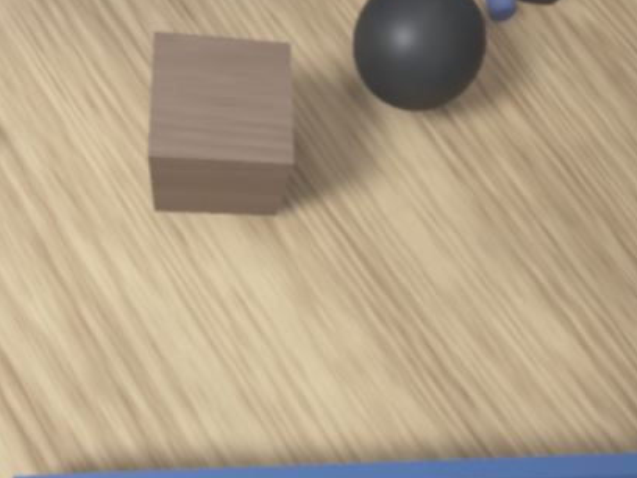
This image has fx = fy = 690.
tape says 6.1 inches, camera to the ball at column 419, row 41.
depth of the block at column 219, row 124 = 5.5 inches
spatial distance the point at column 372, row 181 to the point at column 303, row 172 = 0.7 inches
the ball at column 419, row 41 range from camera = 6.1 inches
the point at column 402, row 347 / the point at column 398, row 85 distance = 2.4 inches
